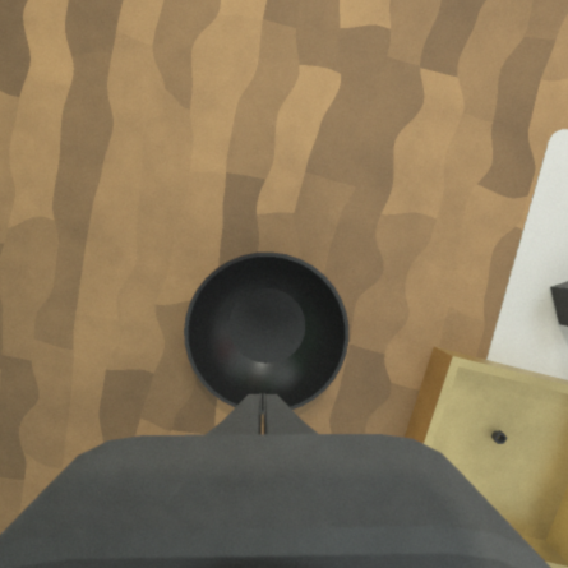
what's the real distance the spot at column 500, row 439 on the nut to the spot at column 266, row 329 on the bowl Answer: approx. 22.5cm
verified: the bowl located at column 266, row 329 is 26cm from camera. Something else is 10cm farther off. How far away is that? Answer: 36cm
